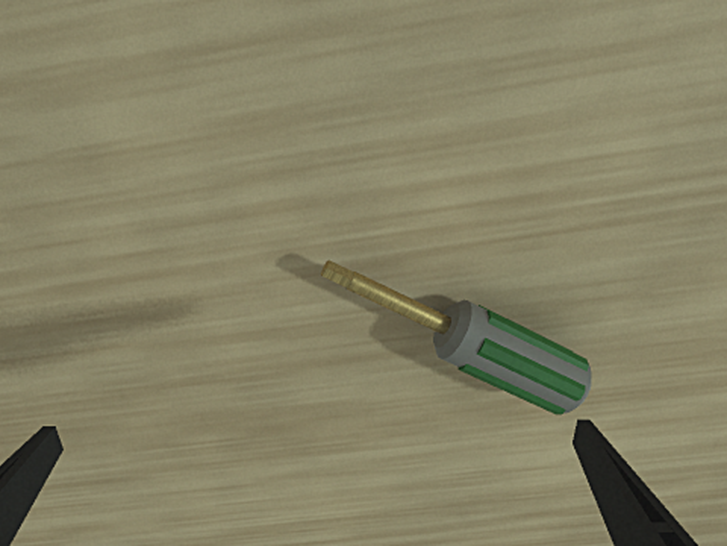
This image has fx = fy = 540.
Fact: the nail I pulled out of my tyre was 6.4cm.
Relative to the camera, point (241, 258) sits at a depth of 20cm.
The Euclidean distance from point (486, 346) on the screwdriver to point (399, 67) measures 10cm.
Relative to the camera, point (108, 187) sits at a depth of 19cm.
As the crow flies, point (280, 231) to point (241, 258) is 2cm.
